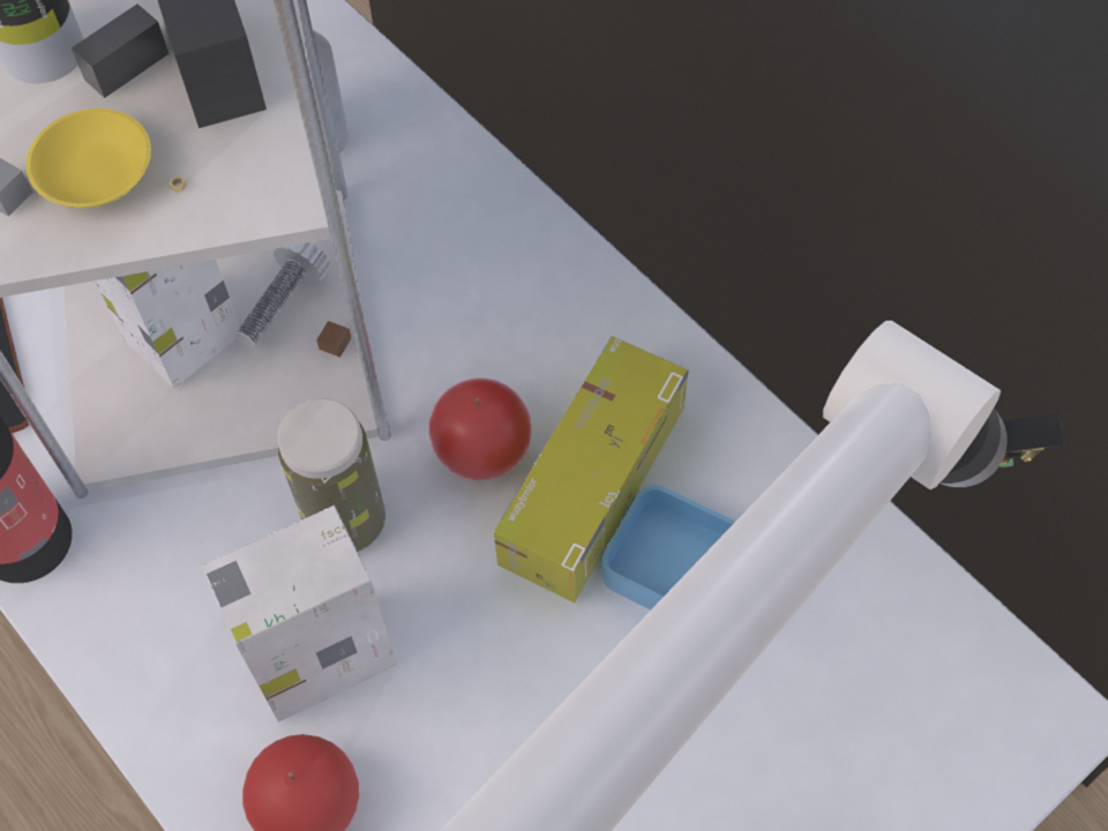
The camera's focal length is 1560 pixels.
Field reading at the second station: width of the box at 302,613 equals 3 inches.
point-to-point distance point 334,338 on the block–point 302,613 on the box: 10.2 inches
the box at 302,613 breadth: 3 inches
